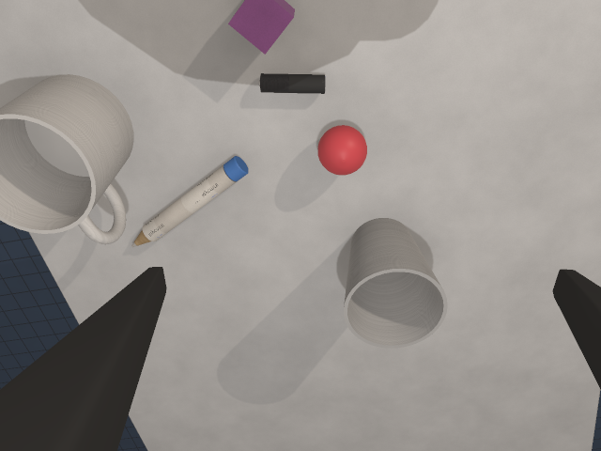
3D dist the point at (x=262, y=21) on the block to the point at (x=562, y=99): 244 mm
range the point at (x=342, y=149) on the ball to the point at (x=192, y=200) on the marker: 138 mm
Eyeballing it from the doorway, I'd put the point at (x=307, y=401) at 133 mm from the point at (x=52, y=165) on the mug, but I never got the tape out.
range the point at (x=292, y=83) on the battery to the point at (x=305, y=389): 354 mm
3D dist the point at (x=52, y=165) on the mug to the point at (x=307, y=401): 371 mm
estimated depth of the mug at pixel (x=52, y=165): 451 mm
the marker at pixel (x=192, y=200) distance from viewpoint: 452 mm
